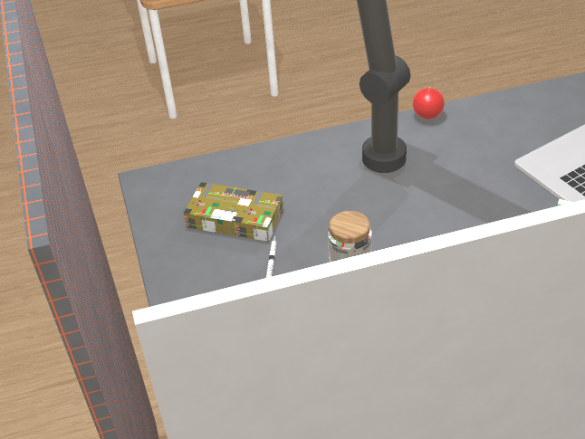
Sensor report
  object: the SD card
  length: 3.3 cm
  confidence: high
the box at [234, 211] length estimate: 17 cm
